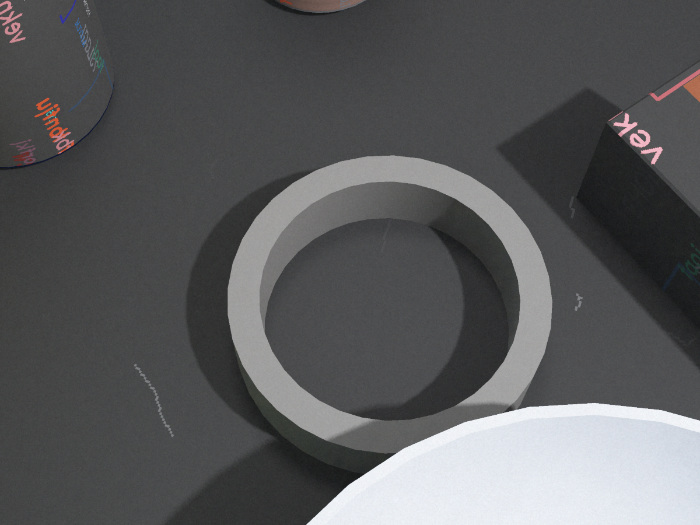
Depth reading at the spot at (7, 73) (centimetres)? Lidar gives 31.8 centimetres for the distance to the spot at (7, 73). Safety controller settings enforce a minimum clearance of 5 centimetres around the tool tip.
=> 31.8 centimetres
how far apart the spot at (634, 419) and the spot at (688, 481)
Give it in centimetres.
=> 2.6 centimetres
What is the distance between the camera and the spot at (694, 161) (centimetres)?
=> 31.4 centimetres
